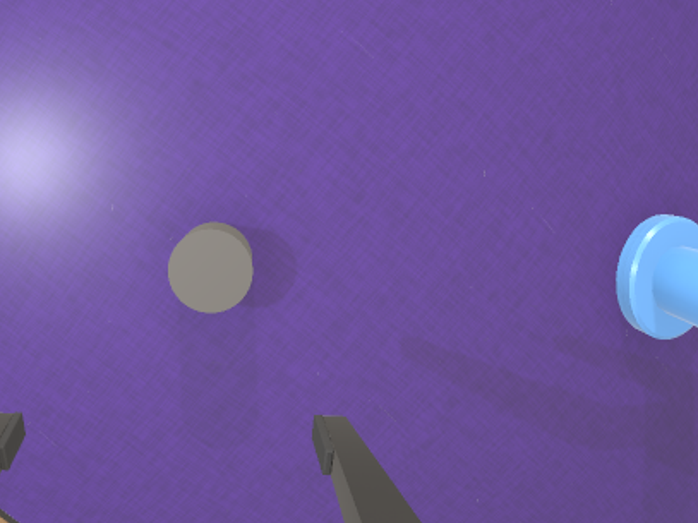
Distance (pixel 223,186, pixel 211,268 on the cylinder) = 6.2 cm
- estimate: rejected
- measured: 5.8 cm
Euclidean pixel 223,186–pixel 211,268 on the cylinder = 5.8 cm
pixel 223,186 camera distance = 32.7 cm
